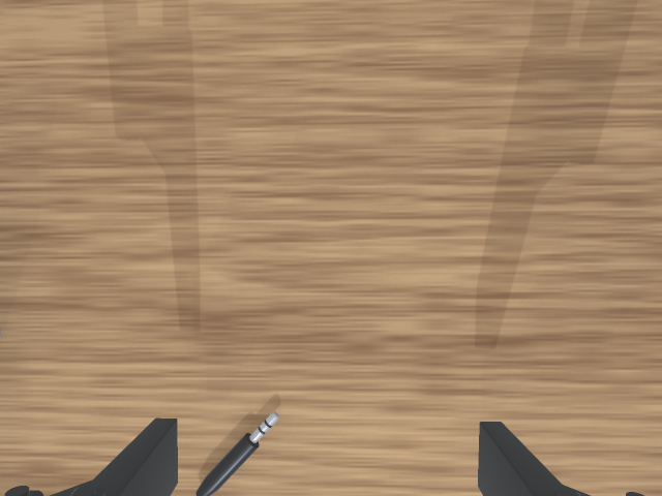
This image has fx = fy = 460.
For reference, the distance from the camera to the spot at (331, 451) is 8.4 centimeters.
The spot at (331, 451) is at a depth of 8.4 centimeters.
